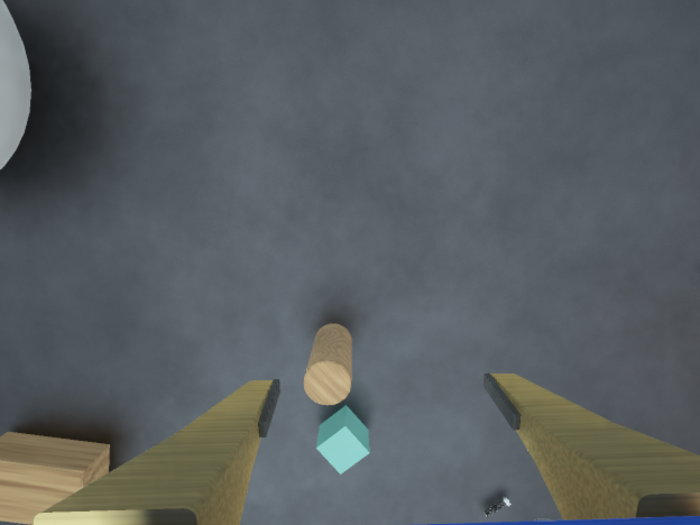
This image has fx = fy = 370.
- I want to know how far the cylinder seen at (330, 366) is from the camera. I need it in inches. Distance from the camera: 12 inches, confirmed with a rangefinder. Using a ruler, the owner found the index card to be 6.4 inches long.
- 12 inches
